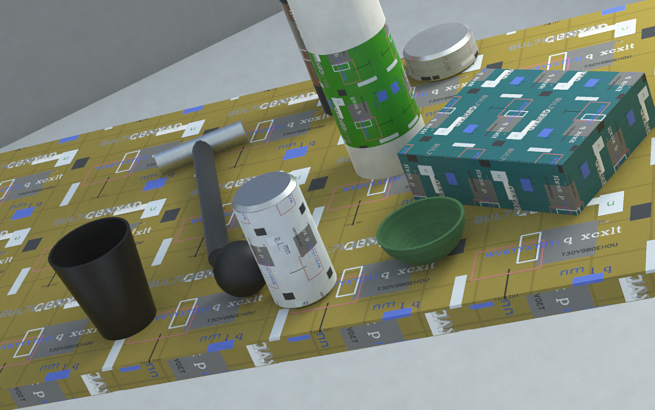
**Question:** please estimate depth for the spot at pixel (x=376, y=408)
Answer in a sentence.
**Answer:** It's roughly 2.64 m from the lens.

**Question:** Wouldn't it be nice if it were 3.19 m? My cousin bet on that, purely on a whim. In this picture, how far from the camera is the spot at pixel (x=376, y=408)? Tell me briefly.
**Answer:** 2.64 m or so.

